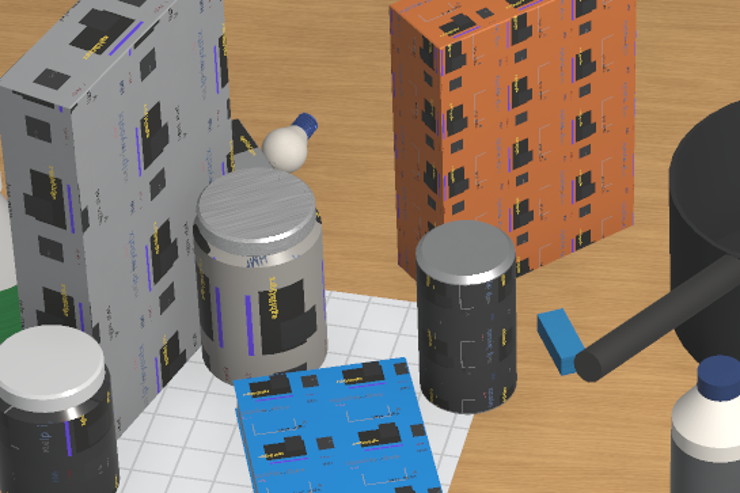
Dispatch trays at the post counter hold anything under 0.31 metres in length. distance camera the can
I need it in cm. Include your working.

Actual size ≈ 13.2 cm
Endpoints: (465, 220), (467, 413)
Apparent size = √((467 - 465)² + (413 - 220)²) = 193 px
Focal length ≈ 4350 px
Distance = focal length × actual size / apparent size = 4350 × 13.2 / 193 = 297.5 cm
